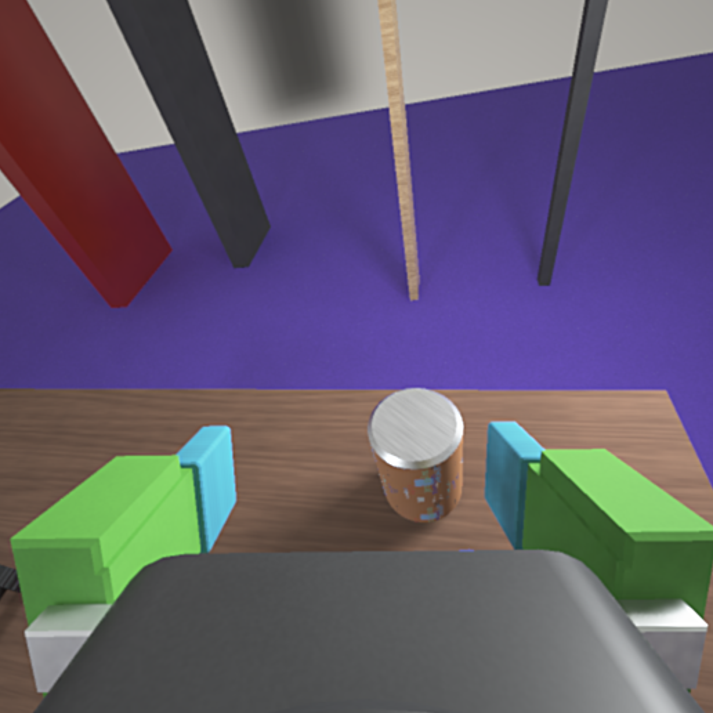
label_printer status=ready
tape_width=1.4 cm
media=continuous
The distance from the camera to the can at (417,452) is 29.4 cm.
